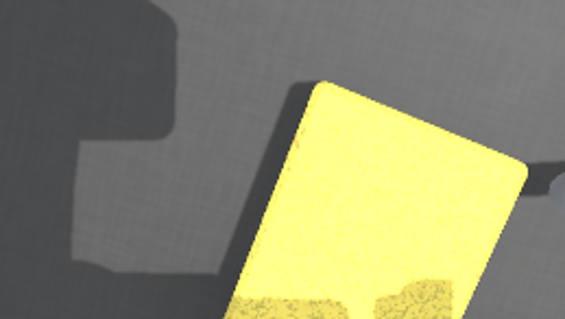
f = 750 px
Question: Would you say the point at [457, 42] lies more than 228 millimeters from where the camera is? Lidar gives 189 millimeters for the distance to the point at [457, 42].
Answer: nope

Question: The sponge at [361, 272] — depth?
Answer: 170 millimeters

